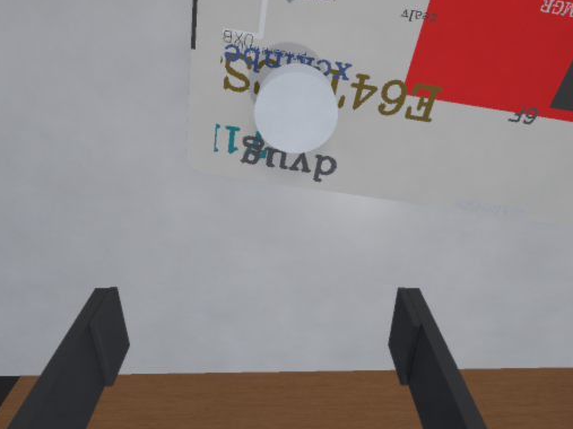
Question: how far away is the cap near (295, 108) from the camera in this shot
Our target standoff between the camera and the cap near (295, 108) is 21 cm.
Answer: Somewhere near 26.7 cm.

